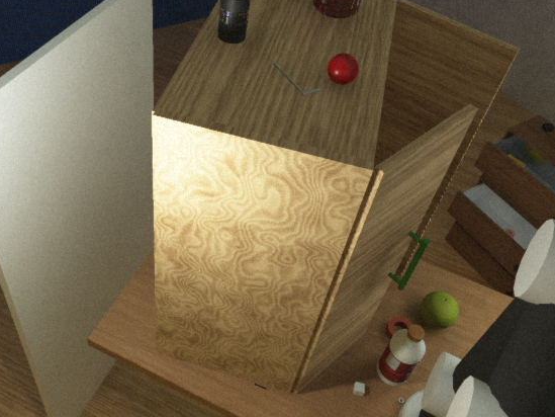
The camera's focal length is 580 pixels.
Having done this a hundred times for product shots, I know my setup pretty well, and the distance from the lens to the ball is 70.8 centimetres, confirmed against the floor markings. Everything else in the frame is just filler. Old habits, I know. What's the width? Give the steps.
Depth ≈ 70.8 cm (from the question)
Edges: (328, 68), (358, 68)
Apparent size = 358 - 328 = 30 px
Physical size = depth · apparent size / focal length = 70.8 · 30 / 580 = 3.7 cm
